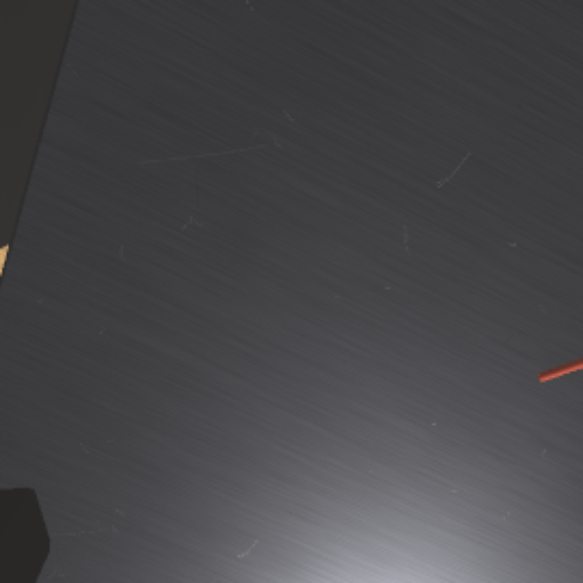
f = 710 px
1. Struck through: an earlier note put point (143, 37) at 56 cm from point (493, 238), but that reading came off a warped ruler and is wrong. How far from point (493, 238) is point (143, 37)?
about 13.2 cm
